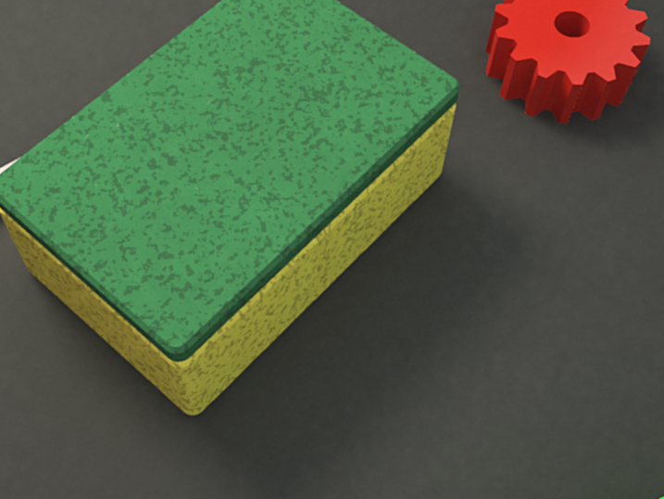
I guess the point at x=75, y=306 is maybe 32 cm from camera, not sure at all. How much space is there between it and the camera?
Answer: 23 cm.
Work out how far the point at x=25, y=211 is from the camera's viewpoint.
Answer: It's roughly 21 cm from the lens.
